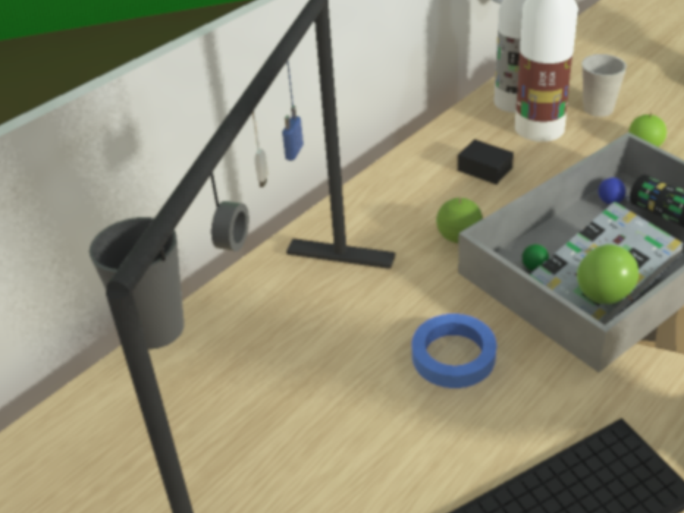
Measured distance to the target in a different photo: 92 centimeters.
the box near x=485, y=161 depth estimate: 147 centimeters.
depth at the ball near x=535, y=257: 128 centimeters.
